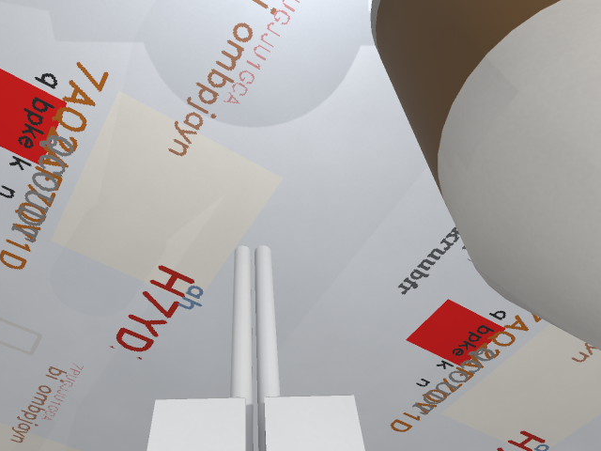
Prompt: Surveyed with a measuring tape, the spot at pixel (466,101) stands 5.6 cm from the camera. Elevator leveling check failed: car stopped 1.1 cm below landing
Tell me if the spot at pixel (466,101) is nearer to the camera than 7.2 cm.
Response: yes

